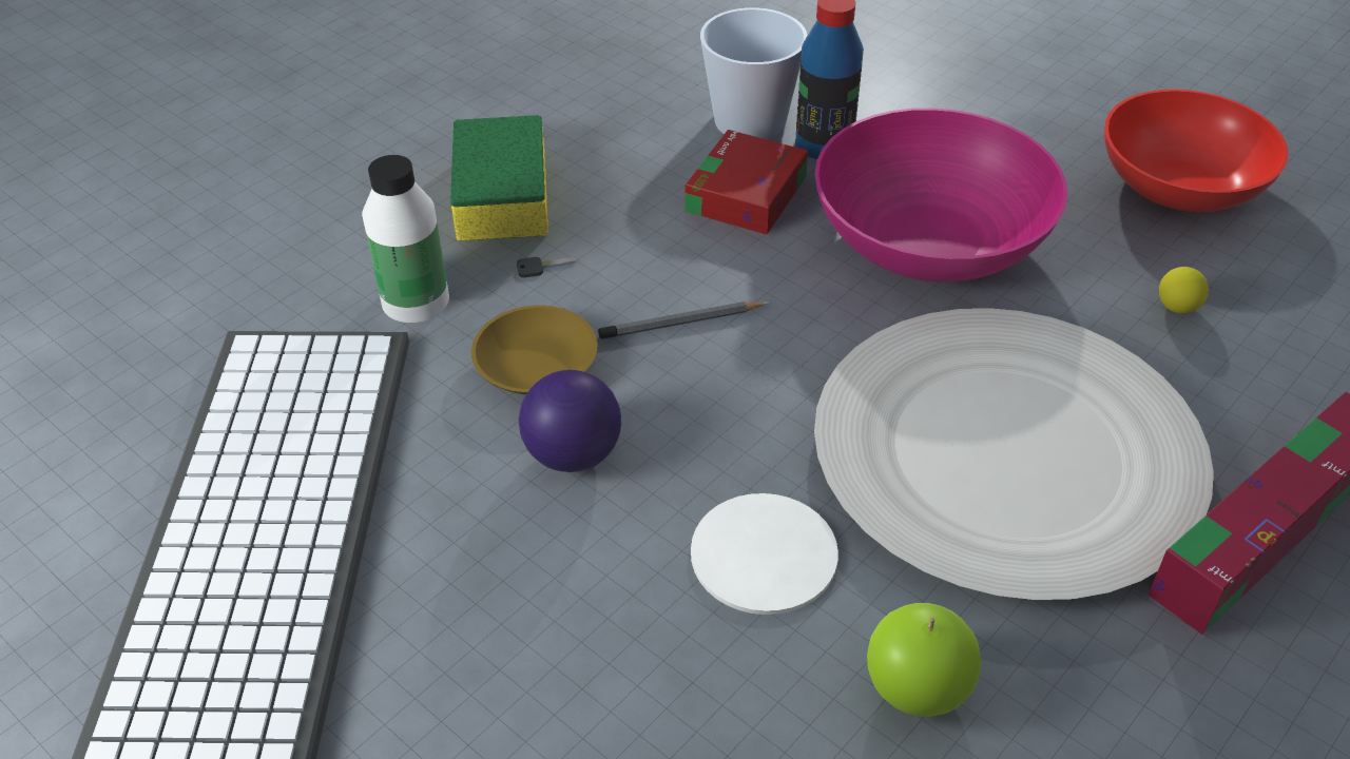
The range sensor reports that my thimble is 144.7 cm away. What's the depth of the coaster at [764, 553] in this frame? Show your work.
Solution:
Physical size ≈ 9.1 cm
Edge pixels: (691, 553), (837, 553)
Size in pixels = 837 − 691 = 146 px
Focal length ≈ 1350 px
Distance = focal length × physical size / size in pixels = 1350 × 9.1 / 146 = 84.1 cm
